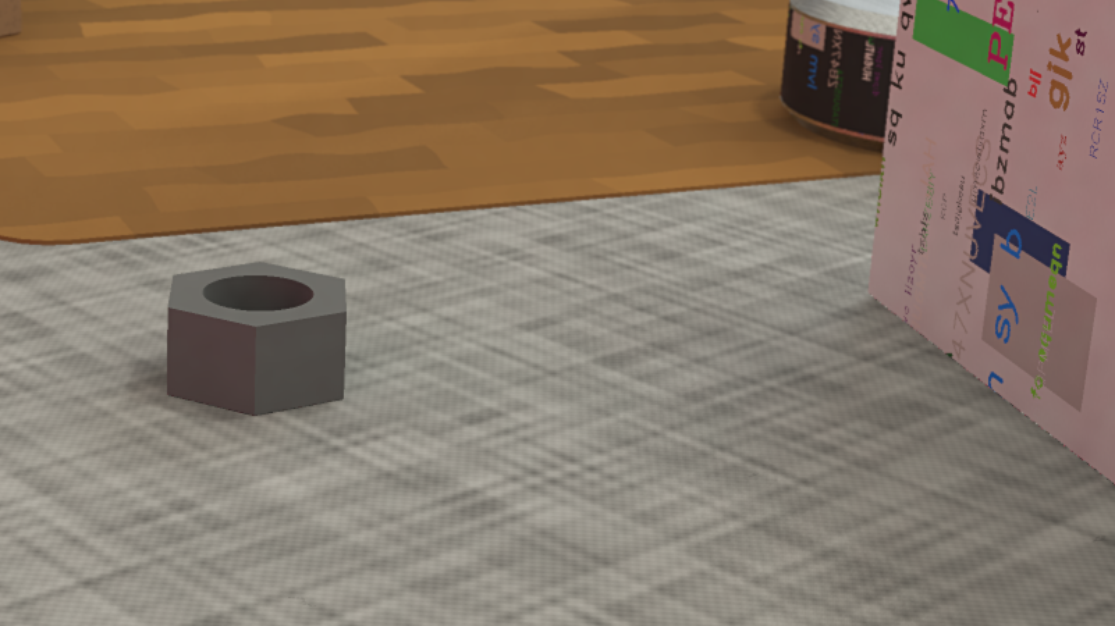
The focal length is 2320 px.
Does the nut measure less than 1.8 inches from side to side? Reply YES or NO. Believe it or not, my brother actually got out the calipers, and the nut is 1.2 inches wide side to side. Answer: YES
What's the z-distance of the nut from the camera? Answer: 15.4 inches
